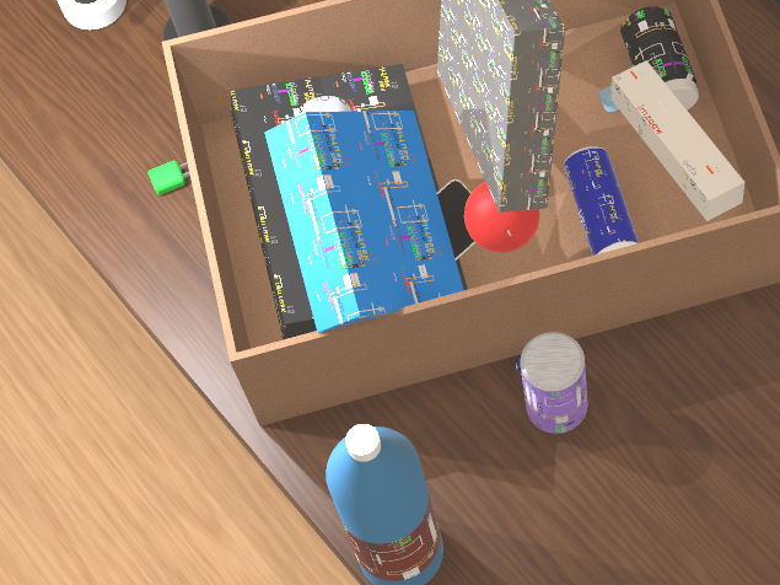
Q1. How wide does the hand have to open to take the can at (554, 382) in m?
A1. roughly 0.06 m

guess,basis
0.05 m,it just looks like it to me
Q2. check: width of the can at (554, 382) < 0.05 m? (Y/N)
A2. N

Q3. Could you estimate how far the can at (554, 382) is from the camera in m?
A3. roughly 1.92 m

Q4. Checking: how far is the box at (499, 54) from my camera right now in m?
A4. roughly 1.89 m

